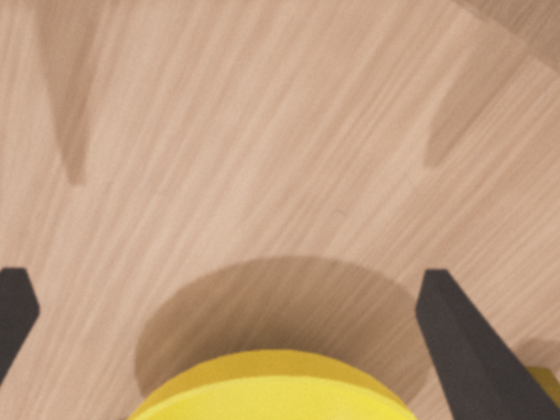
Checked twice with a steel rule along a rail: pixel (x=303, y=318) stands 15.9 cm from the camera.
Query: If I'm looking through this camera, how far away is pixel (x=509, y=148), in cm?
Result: 12.8
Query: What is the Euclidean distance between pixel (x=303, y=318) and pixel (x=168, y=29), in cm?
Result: 10.6
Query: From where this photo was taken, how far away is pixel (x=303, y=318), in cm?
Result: 15.9
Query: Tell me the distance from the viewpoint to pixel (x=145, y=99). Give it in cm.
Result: 11.2
